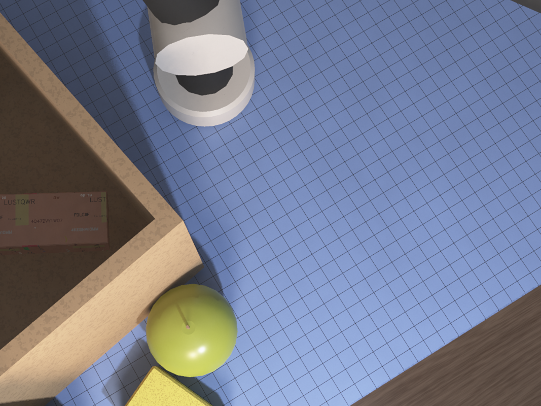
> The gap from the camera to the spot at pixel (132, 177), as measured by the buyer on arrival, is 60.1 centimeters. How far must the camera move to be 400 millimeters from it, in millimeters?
That would be 201 millimeters.
